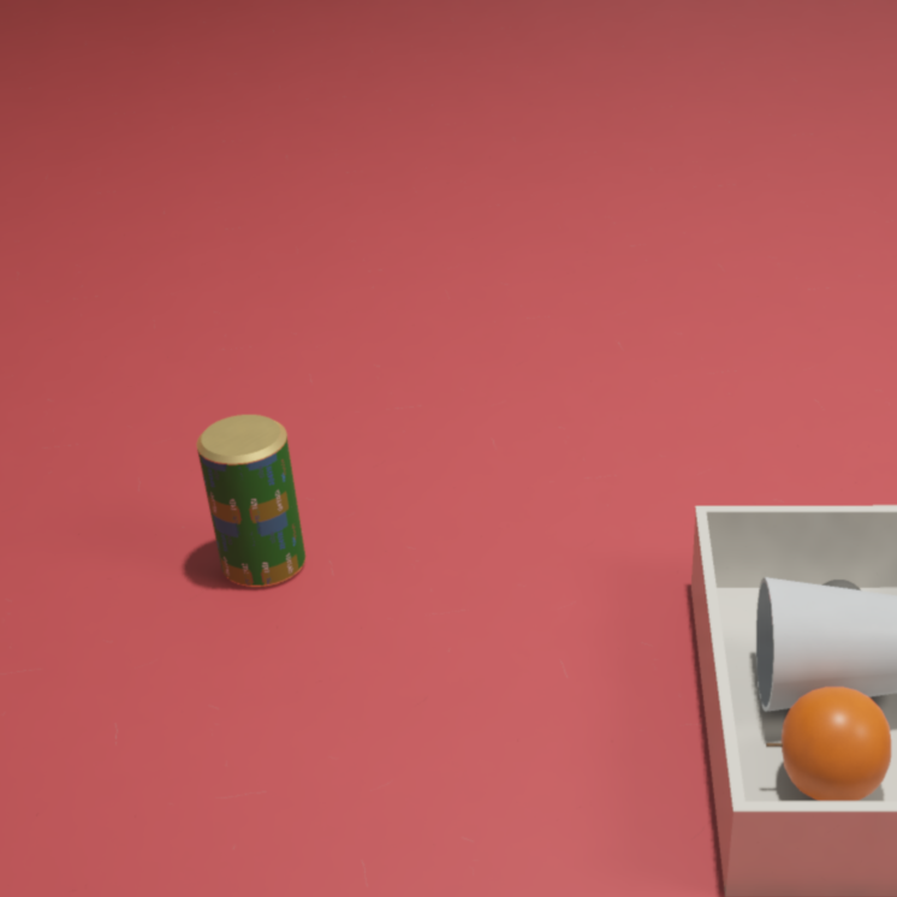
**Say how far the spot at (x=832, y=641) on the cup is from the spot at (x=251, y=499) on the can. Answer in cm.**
Somewhere around 43.4 cm.

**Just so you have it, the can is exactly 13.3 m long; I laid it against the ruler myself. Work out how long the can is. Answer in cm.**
13.3 m can't be right. It looks like about 13.3 cm.

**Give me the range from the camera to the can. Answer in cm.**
Close to 97.8 cm.

